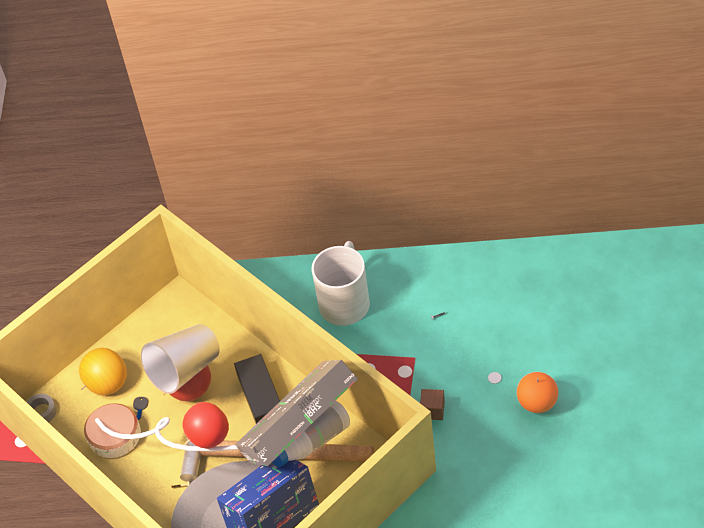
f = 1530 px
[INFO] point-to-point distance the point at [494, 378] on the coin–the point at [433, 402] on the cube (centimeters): 12
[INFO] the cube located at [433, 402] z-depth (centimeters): 237
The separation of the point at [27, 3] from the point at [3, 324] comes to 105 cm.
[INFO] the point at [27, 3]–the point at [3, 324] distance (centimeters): 105
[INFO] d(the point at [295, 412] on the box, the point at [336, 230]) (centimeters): 97
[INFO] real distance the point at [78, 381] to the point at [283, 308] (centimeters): 40
